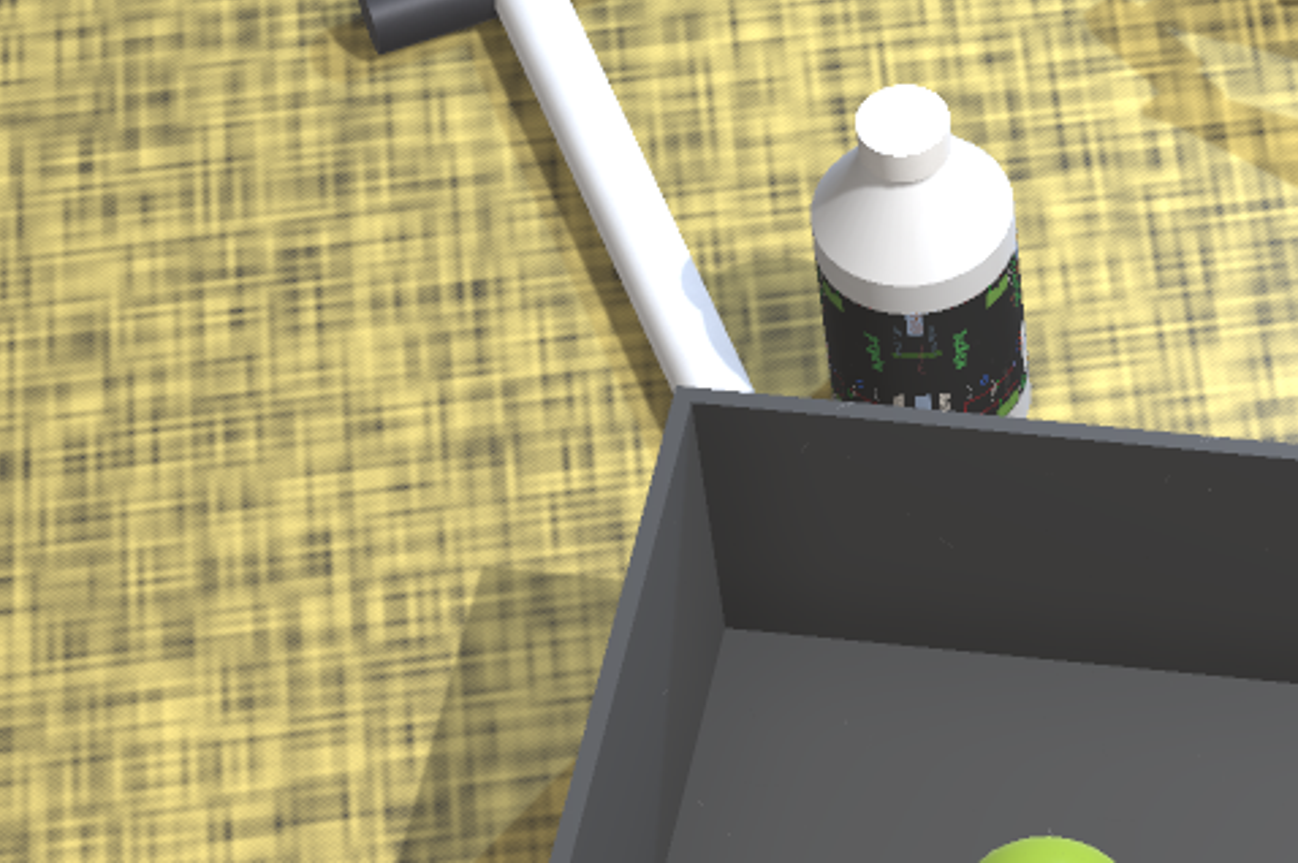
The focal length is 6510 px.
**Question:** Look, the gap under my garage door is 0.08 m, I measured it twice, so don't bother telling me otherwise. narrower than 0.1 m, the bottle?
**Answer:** Yep.

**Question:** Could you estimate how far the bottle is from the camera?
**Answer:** 2.09 m.

